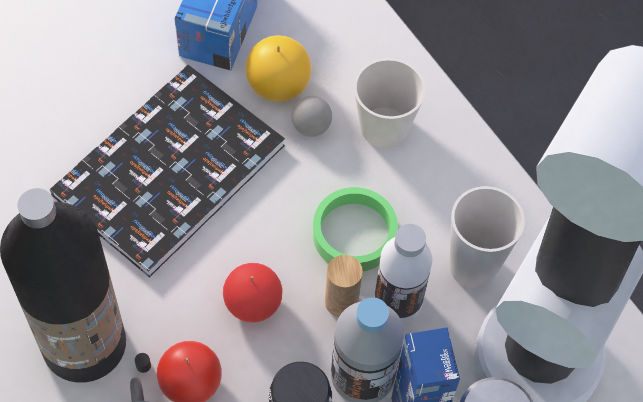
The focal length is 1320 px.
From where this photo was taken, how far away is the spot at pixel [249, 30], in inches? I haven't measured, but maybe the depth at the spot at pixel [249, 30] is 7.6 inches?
61.8 inches

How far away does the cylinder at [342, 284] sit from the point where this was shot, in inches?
52.5 inches

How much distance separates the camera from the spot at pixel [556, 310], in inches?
45.5 inches

